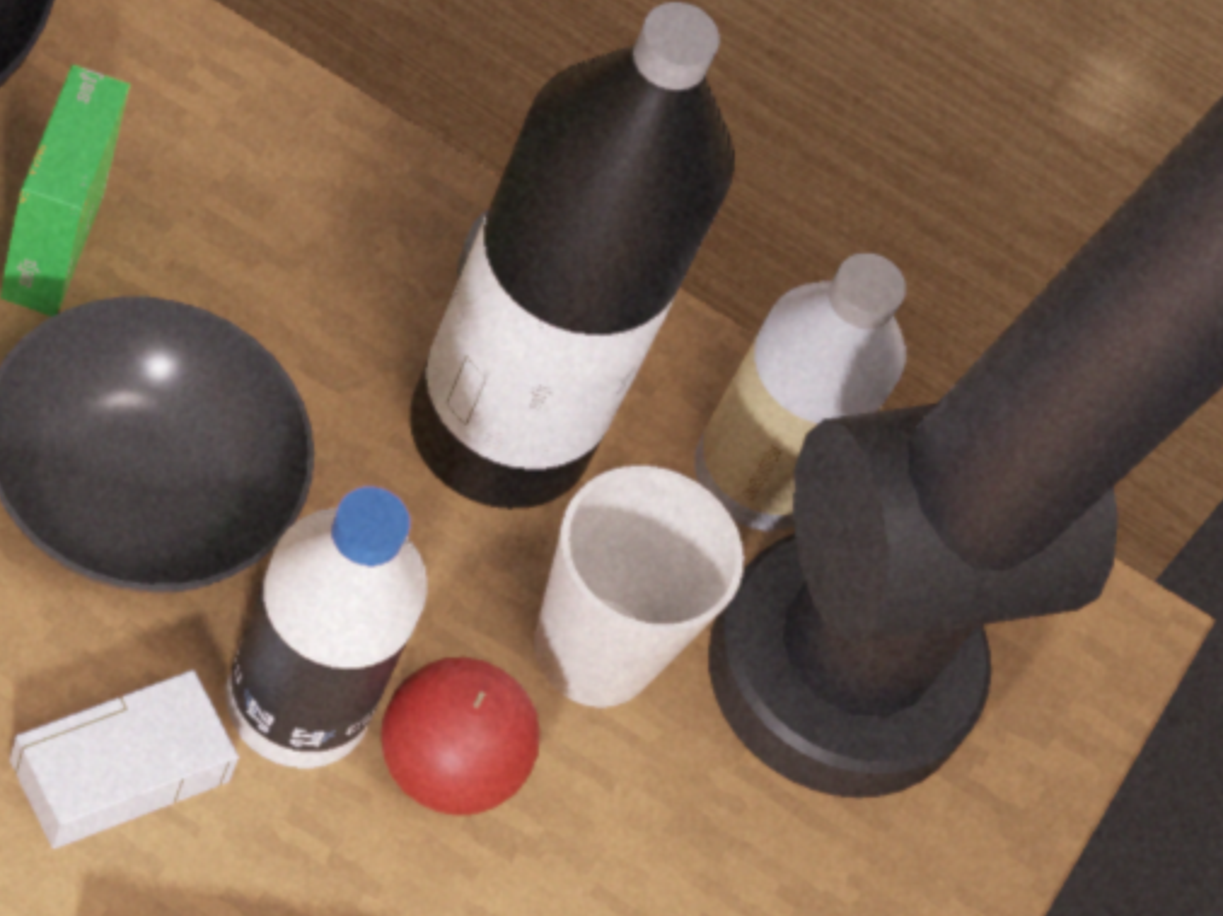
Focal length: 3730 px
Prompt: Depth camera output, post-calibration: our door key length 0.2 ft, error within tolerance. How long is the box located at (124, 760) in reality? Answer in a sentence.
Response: It measures roughly 0.3 ft.

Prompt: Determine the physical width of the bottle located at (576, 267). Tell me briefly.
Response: Looks like 0.3 ft.

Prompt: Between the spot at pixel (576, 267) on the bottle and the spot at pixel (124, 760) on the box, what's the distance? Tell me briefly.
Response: Roughly 0.9 ft.

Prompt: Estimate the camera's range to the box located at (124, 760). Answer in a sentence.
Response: Its depth is about 5.2 ft.

